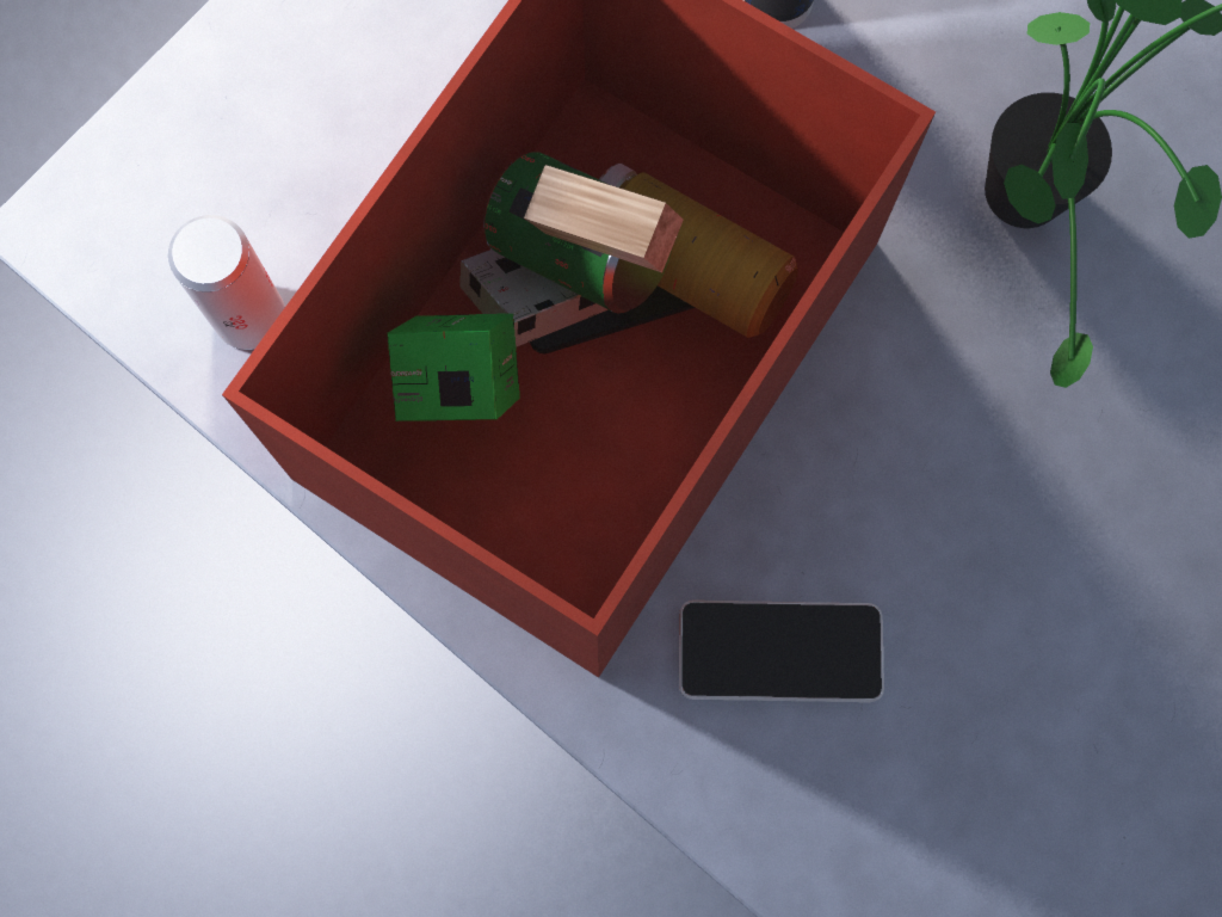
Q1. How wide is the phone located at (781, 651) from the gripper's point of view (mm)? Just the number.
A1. 67

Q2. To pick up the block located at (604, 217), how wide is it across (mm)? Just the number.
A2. 40

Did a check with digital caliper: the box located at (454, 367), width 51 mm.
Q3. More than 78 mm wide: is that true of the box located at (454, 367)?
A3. no

